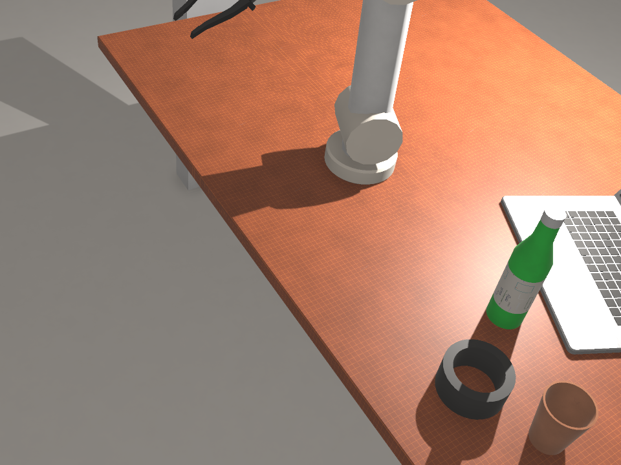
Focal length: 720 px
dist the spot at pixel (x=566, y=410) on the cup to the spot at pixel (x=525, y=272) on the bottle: 20.1 cm
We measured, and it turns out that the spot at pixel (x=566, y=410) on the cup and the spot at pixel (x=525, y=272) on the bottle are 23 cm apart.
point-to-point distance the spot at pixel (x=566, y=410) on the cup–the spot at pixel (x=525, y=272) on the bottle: 23 cm
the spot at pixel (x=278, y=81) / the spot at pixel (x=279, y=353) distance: 100.3 cm
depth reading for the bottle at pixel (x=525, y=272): 120 cm
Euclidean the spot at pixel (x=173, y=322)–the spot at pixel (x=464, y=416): 146.2 cm
